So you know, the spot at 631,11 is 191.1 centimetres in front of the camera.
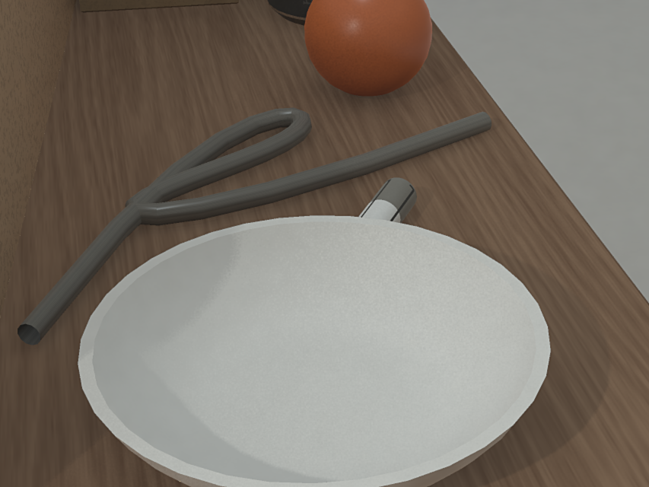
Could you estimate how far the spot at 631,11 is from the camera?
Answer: 191.1 centimetres
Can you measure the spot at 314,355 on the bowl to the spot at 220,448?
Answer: 3 centimetres
